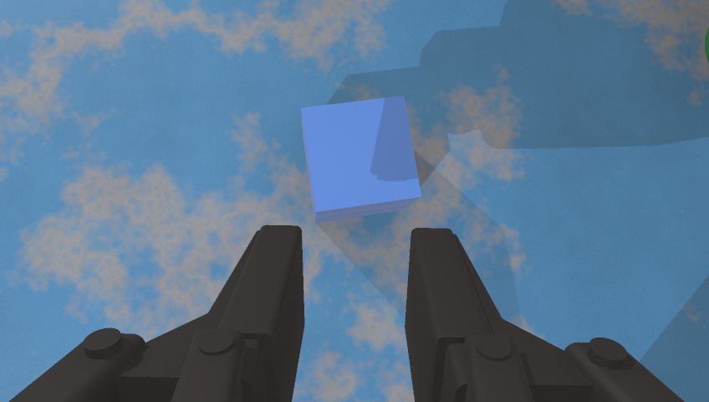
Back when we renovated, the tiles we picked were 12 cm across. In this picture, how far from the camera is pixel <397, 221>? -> The camera is 22.3 cm from pixel <397, 221>.
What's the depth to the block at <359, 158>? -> Its depth is about 18.4 cm.
